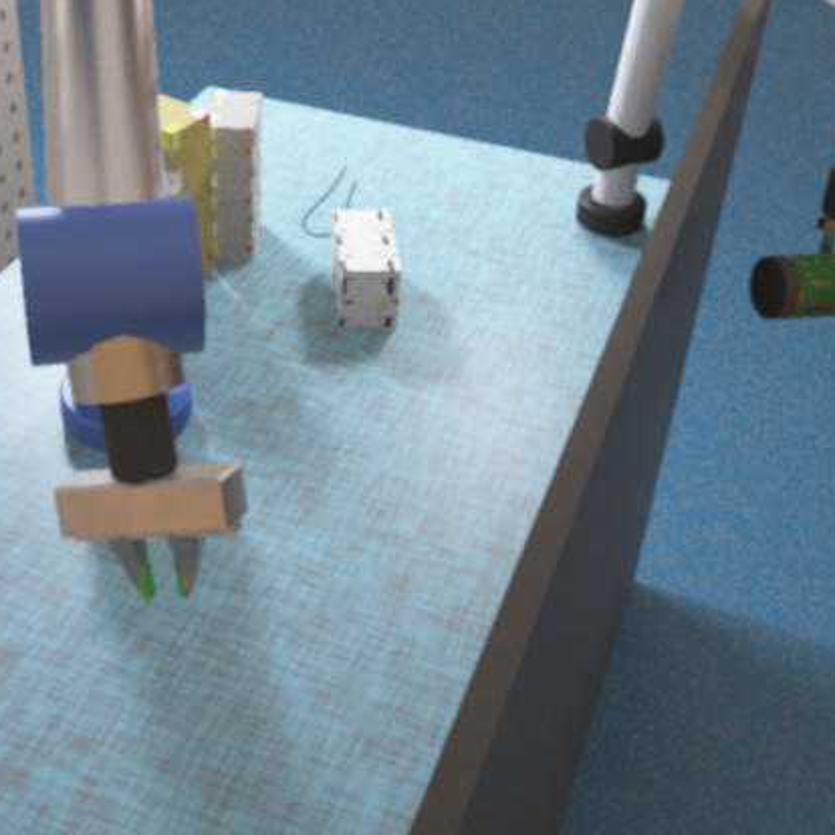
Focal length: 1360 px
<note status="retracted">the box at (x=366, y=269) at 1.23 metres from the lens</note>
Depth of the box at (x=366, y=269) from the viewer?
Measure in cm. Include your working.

True size: about 7.8 cm
Edge pixels: (331, 268), (400, 268)
Apparent size = 400 - 331 = 69 px
Depth = focal length * true size / apparent size = 1360 * 7.8 / 69 = 153.7 cm
